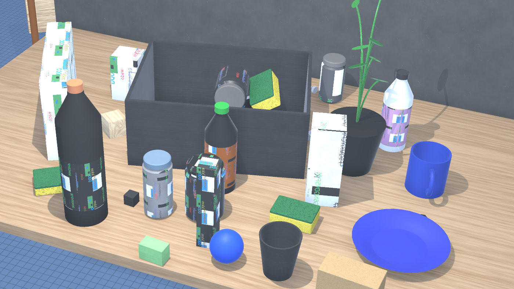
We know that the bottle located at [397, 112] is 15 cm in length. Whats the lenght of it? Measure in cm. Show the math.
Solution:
True size: about 15.0 cm (from the question)
There's nothing to calculate: the length is 15.0 cm.
